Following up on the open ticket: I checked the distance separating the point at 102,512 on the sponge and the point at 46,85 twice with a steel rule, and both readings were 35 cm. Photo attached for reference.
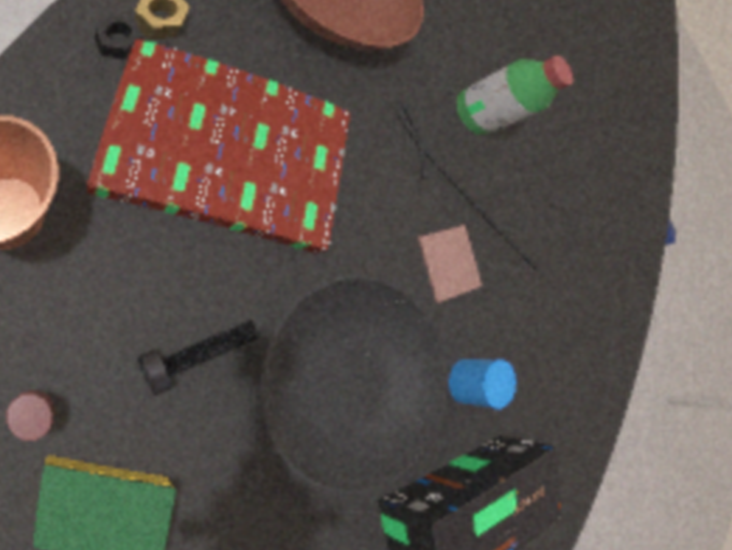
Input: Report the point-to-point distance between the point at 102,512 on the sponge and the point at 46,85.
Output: 35 cm
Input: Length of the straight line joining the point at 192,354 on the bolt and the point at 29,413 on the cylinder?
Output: 13 cm
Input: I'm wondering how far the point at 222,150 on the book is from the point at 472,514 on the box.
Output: 38.4 cm
